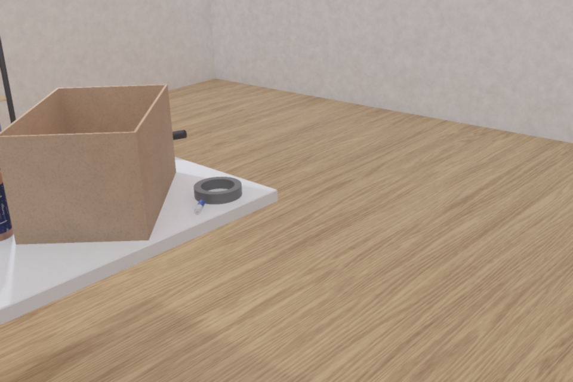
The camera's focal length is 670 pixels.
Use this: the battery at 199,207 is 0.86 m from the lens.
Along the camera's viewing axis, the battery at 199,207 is 0.86 m out.
